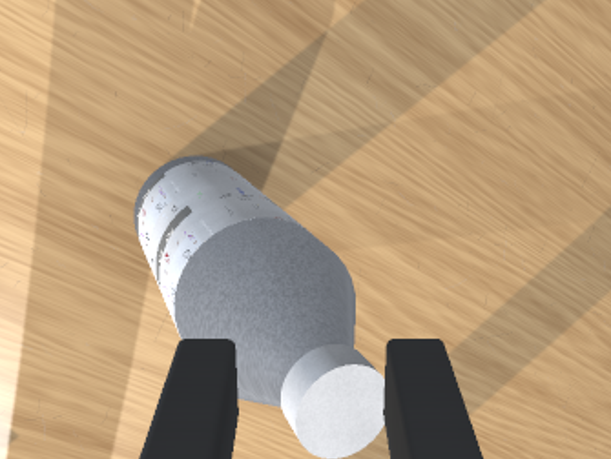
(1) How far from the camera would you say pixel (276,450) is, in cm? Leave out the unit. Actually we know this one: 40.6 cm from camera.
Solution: 40.6
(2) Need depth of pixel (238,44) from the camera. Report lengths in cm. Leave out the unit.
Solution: 32.5
